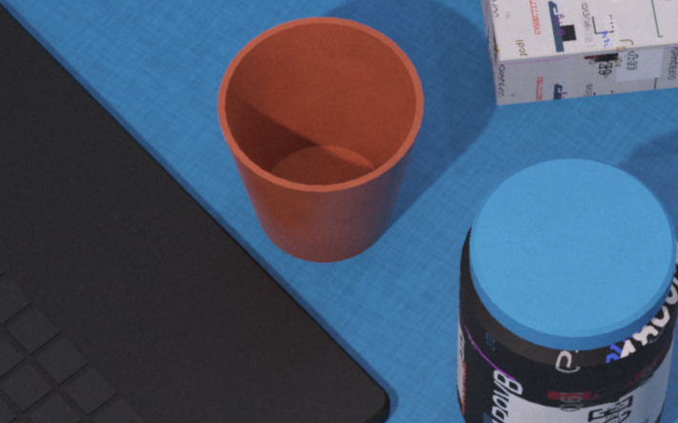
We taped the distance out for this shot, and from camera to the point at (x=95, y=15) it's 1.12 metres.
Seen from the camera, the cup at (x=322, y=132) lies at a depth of 1.08 metres.
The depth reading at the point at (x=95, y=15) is 1.12 metres.
